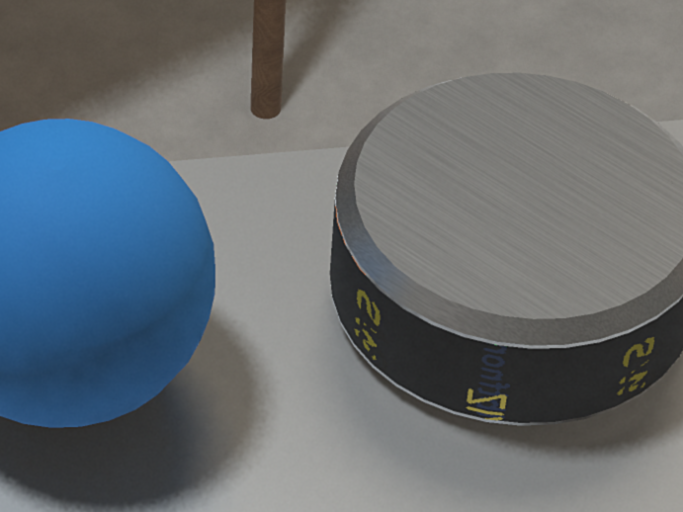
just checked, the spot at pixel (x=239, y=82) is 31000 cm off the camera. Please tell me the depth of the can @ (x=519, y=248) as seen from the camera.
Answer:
Approximately 57 cm.
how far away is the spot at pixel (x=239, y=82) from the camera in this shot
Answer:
31000 cm can't be right. It looks like about 236 cm.
